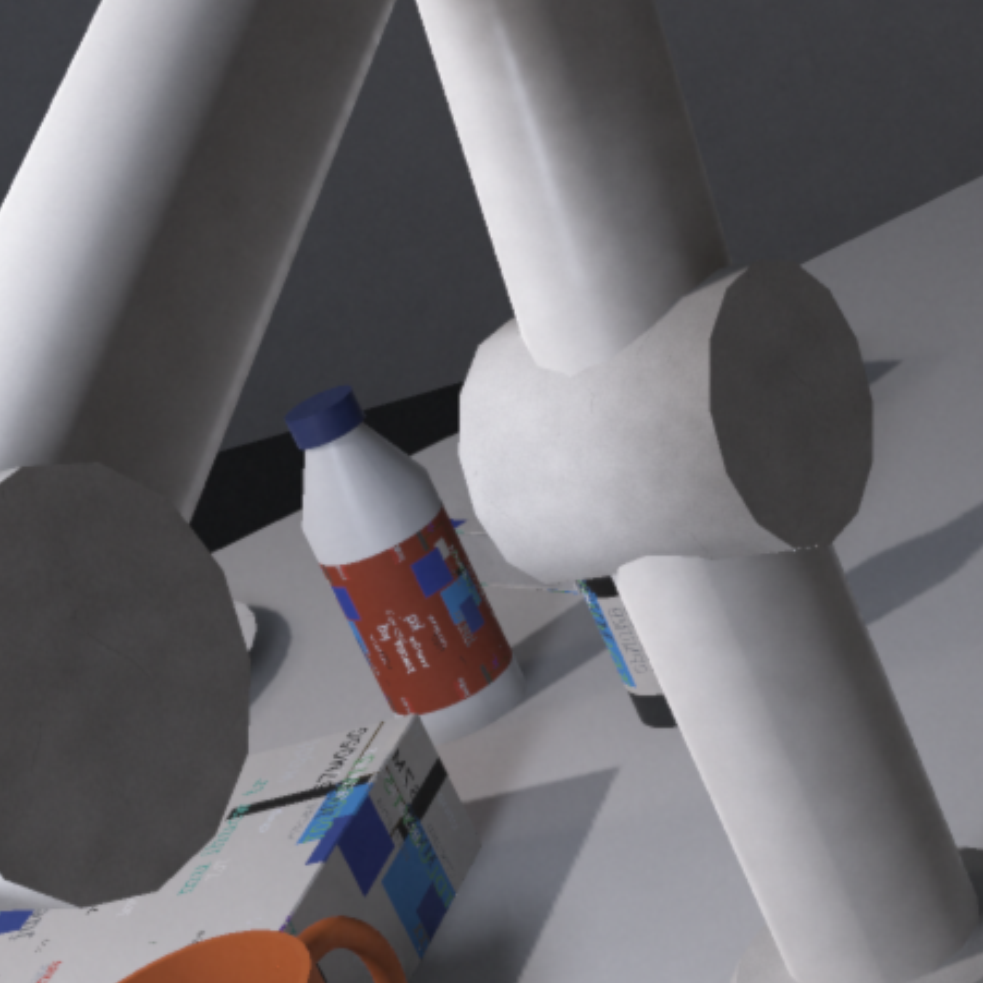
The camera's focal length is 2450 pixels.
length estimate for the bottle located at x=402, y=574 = 152 millimeters
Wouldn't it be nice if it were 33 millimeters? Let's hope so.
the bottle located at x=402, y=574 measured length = 152 millimeters
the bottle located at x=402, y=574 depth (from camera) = 988 millimeters
